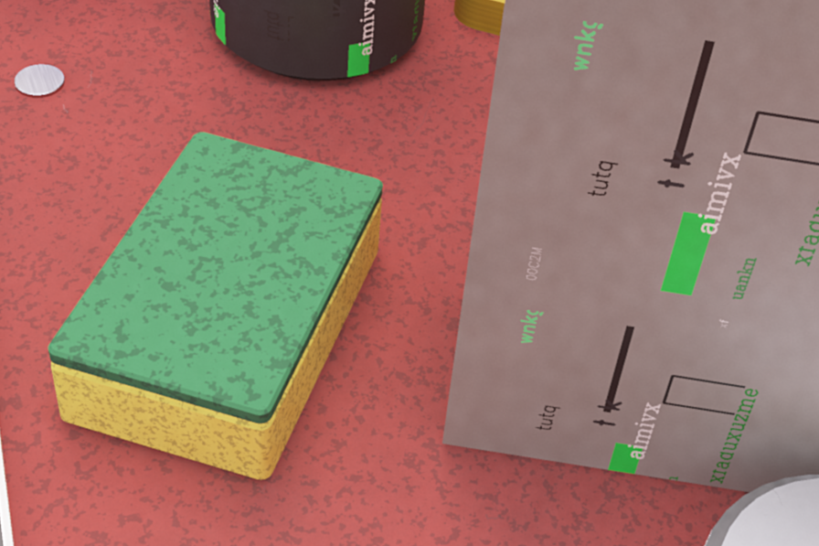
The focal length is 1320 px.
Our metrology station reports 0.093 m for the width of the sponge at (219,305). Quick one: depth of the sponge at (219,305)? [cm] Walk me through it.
True size = 9.3 cm (from the question)
Edges: (114, 249), (329, 351)
Apparent size = √((329 − 114)² + (351 − 249)²) = 238 px
Distance = focal length × true size / apparent size = 1320 × 9.3 / 238 = 51.6 cm
